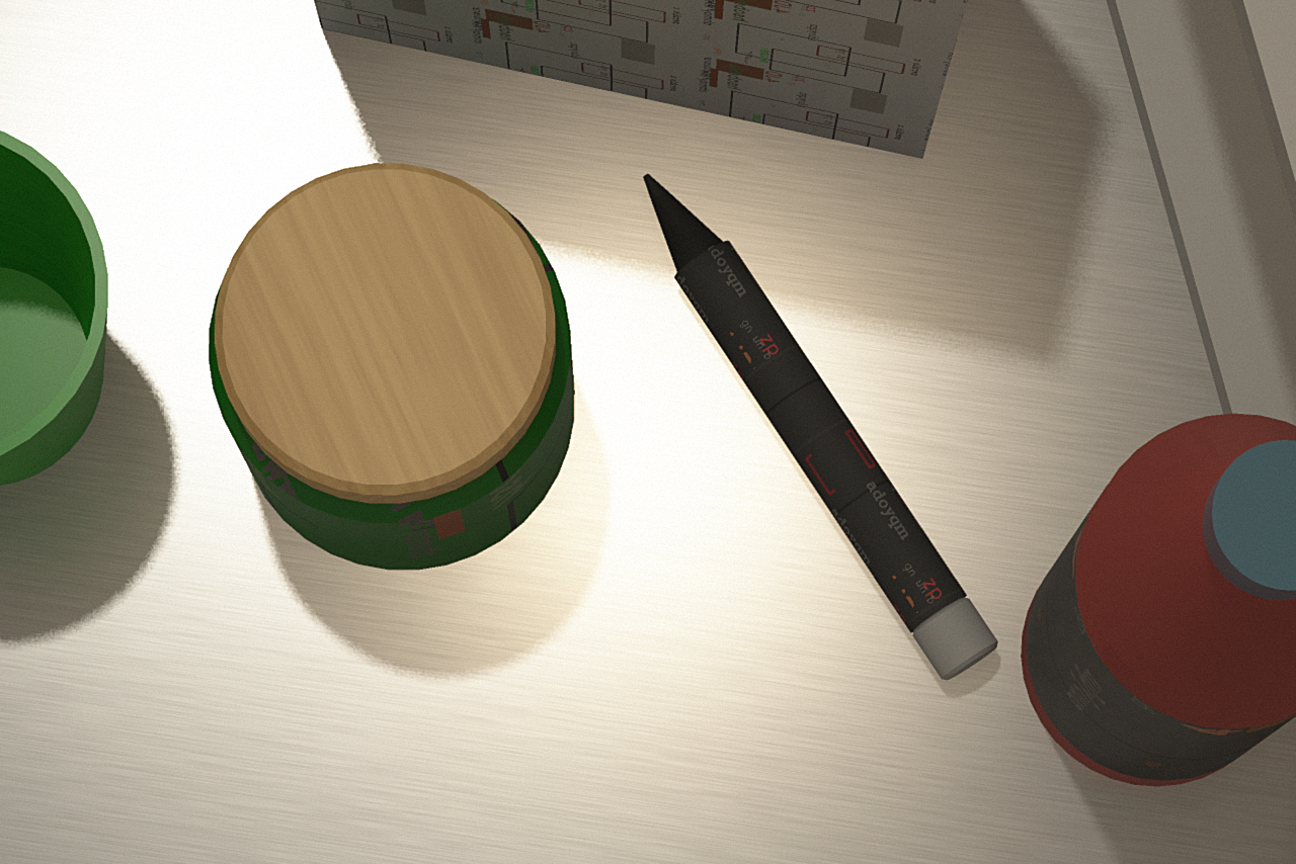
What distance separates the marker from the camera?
968mm
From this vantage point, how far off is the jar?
891mm
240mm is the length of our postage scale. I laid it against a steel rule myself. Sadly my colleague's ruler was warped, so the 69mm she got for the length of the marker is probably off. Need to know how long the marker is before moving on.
147mm
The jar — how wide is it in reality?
83mm
